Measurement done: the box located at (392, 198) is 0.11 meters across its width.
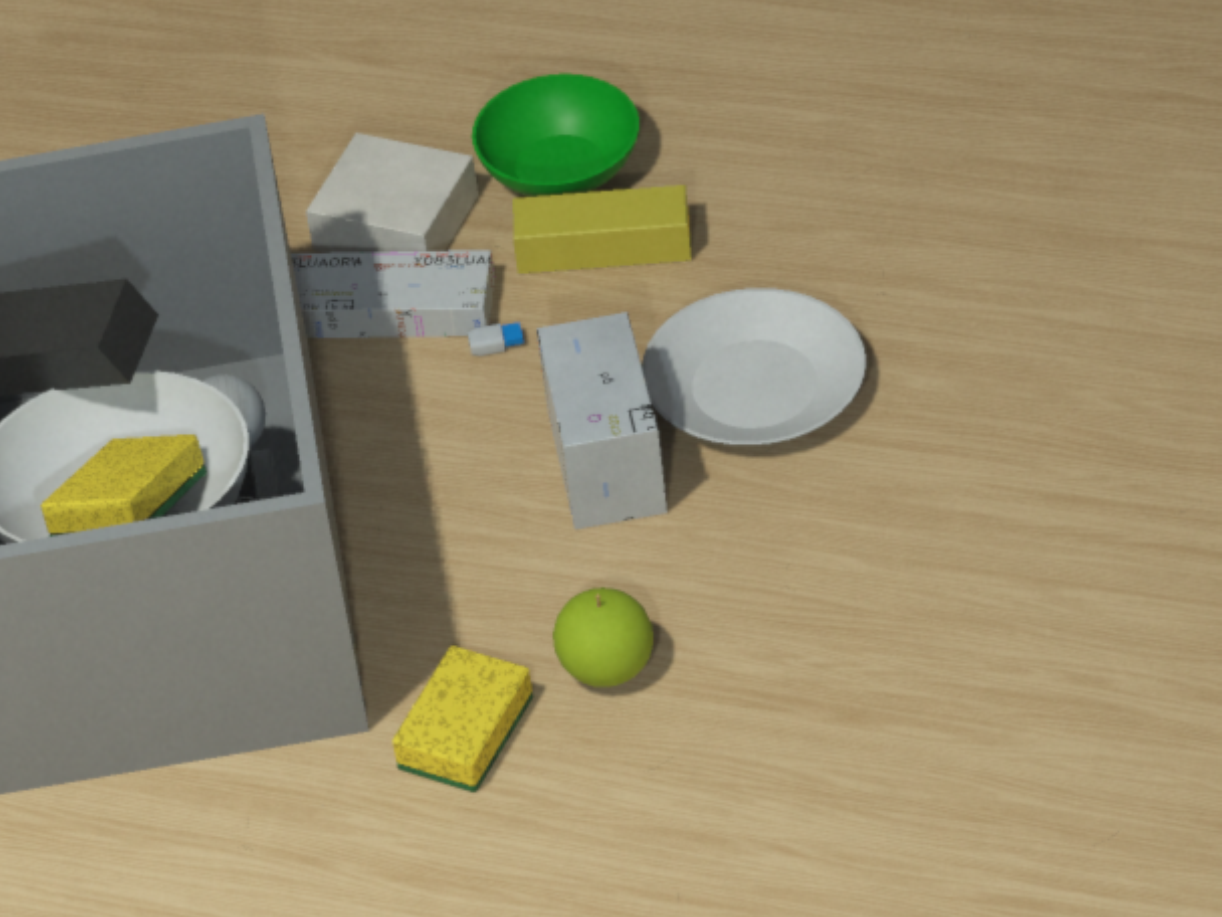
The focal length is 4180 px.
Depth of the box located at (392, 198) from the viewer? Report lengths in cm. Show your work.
Physical span ~ 11.0 cm (as stated)
Edges: (323, 189), (463, 217)
Apparent span = sqrt((463 - 323)**2 + (217 - 189)**2) = 143 px
Depth = focal length * physical span / apparent span = 4180 * 11.0 / 143 = 321.5 cm
